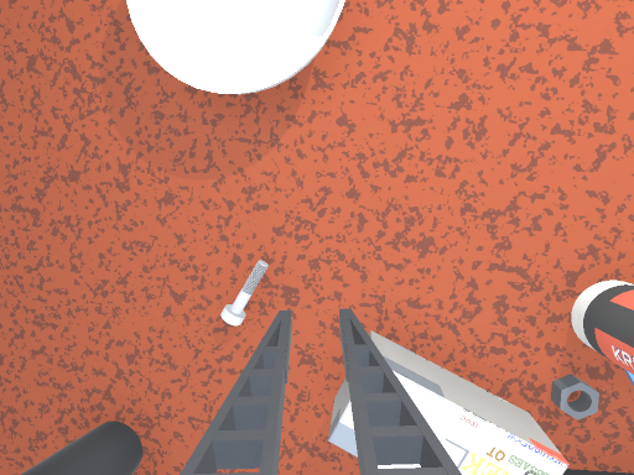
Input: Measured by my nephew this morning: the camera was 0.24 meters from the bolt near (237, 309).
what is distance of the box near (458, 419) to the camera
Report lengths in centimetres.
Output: 18.9
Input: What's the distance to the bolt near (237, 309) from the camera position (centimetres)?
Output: 24
